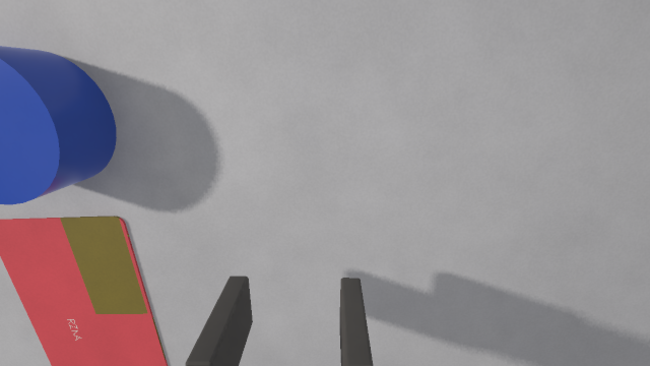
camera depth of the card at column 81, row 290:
119 mm
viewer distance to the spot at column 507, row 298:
112 mm
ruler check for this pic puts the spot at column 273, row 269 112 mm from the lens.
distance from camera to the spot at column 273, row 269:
112 mm
